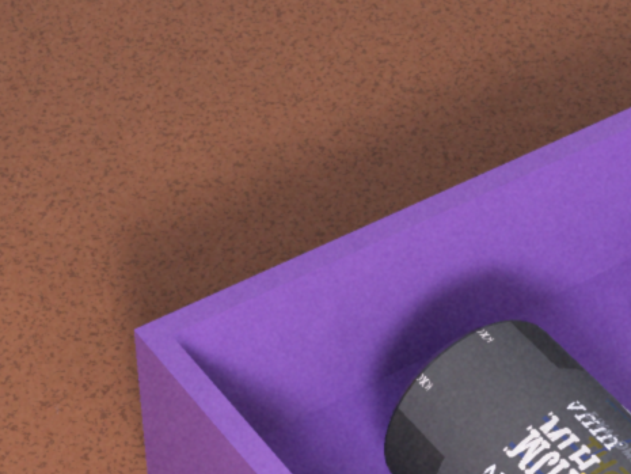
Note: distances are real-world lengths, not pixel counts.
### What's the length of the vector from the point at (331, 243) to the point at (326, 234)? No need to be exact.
about 12 cm

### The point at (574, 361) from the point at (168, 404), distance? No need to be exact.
about 14 cm

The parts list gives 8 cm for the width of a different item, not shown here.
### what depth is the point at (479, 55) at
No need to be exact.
about 96 cm

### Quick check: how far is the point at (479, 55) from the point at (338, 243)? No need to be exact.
about 23 cm

